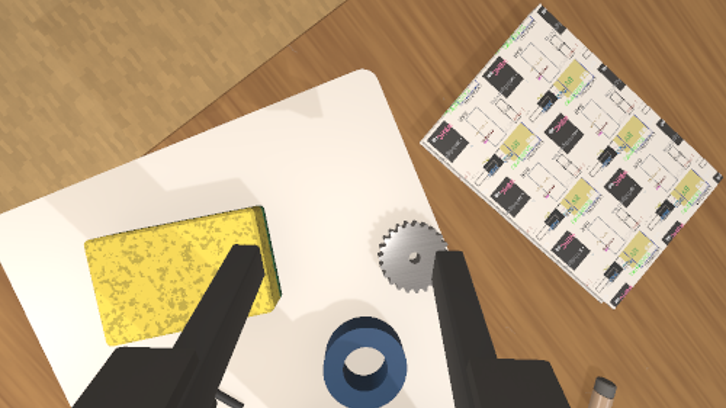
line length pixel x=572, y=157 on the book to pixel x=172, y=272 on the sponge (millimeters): 293
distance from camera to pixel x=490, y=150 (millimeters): 232
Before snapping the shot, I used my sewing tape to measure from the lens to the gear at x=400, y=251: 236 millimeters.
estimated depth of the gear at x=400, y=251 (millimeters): 236
